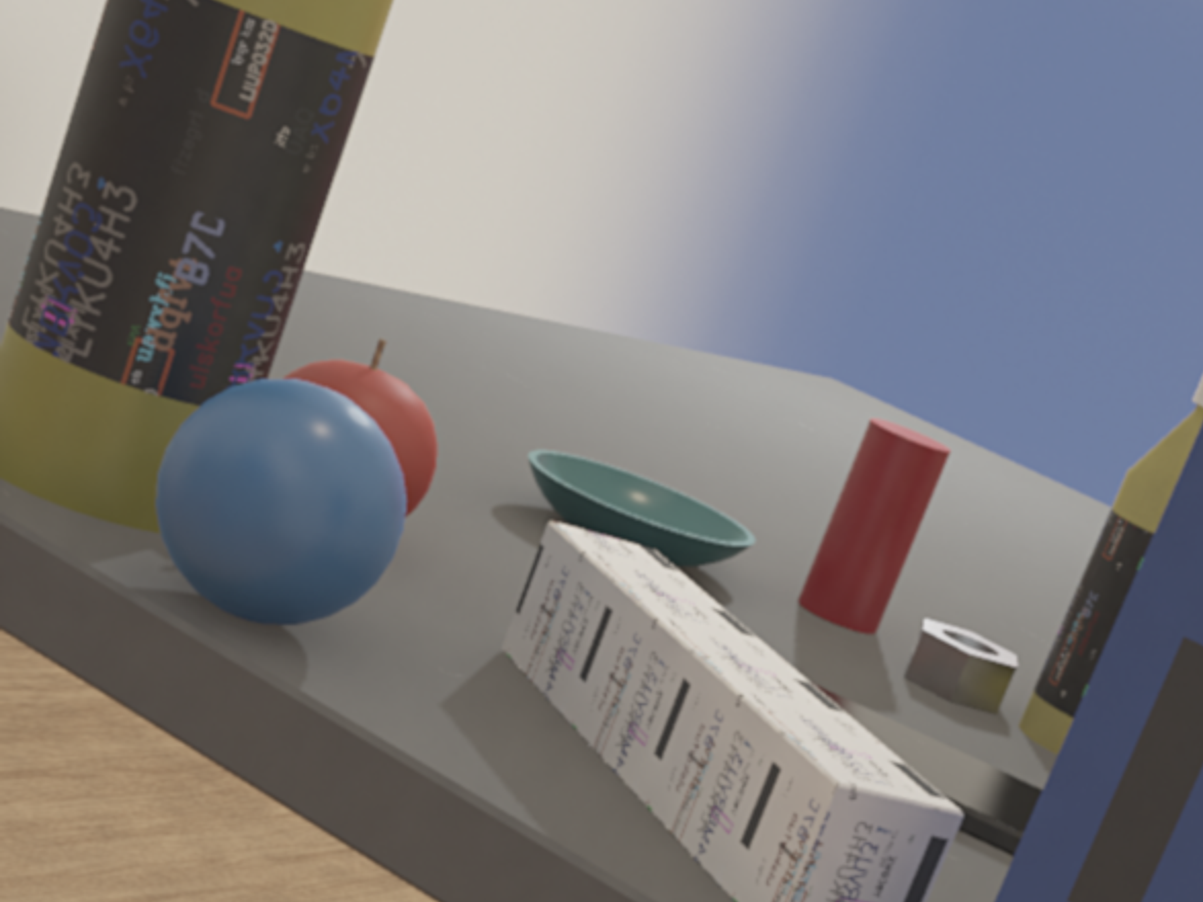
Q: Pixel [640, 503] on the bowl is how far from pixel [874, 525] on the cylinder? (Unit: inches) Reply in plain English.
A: The direct distance between pixel [874, 525] on the cylinder and pixel [640, 503] on the bowl works out to 4 inches.
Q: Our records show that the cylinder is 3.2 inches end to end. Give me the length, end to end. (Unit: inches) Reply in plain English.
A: The span of the cylinder along its longest direction is 3.2 inches.
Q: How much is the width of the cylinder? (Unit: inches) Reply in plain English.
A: Measured across, the cylinder comes to 1.3 inches.
